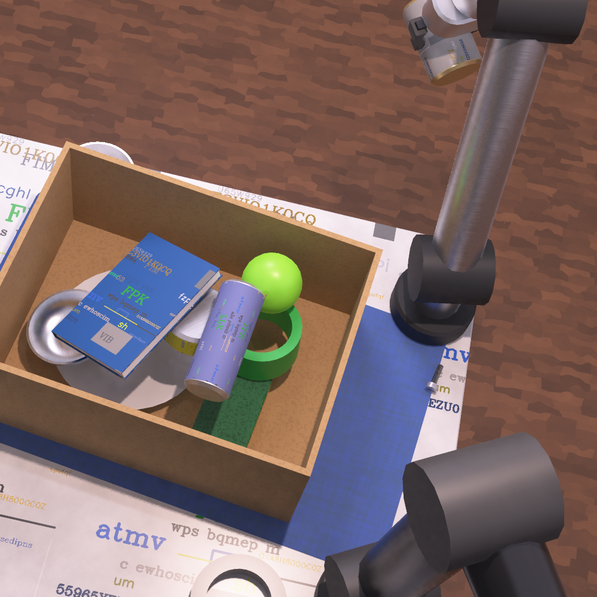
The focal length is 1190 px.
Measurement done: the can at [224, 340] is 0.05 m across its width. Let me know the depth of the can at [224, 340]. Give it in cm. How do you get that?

Real size = 5.0 cm (your figure)
Edges: (203, 332), (246, 348)
Size in the image = √((246 − 203)² + (348 − 332)²) = 46 px
Distance from the camera = focal length × real size / size in the image = 1190 × 5.0 / 46 = 129.3 cm
